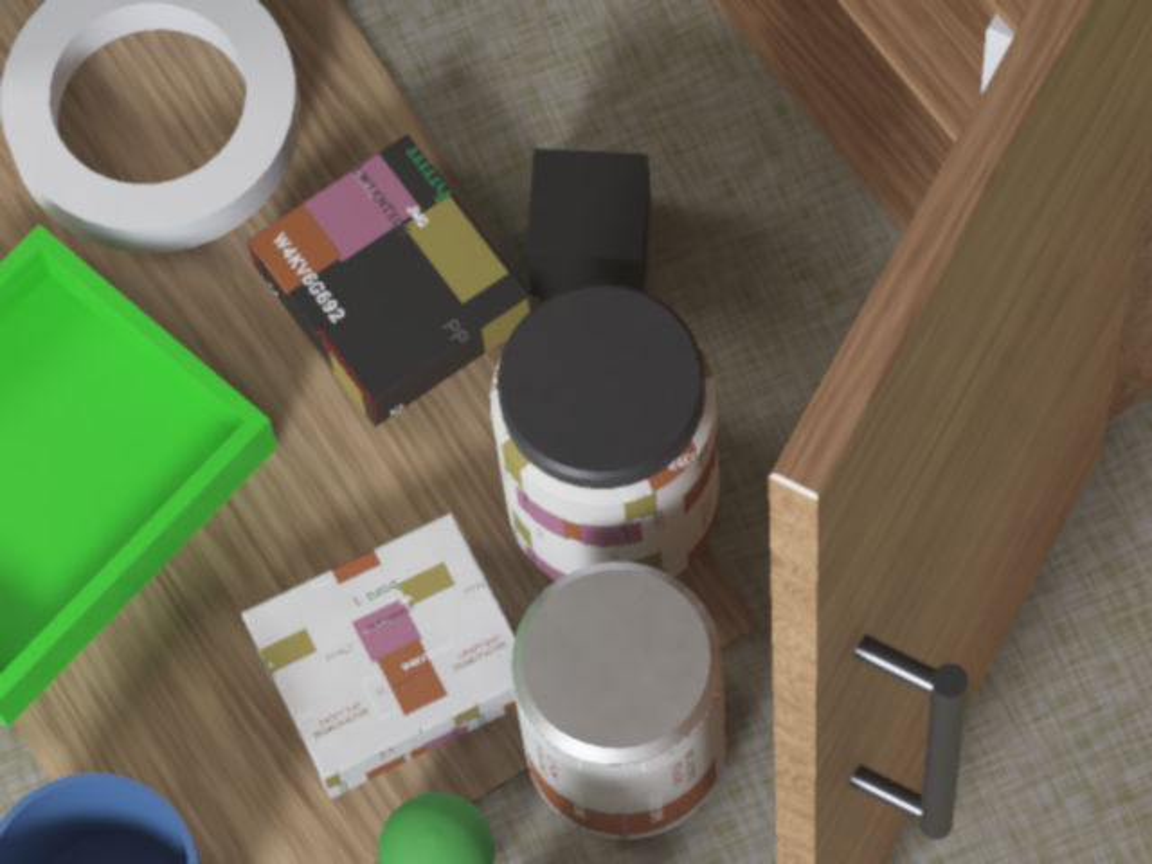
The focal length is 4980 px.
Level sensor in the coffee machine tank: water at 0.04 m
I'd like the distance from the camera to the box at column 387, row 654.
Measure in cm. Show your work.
Physical size ~ 8.6 cm
Endpoints: (284, 706), (496, 603)
Apparent size = sqrt((496 - 284)**2 + (706 - 603)**2) = 236 px
Depth = focal length * physical size / apparent size = 4980 * 8.6 / 236 = 181.5 cm
